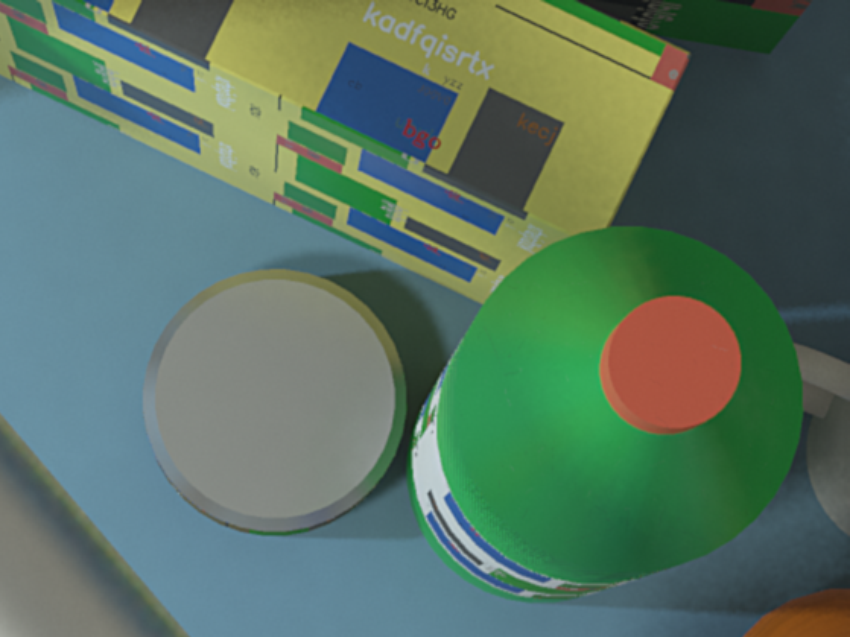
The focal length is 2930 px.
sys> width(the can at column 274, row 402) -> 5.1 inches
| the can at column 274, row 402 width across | 5.1 inches |
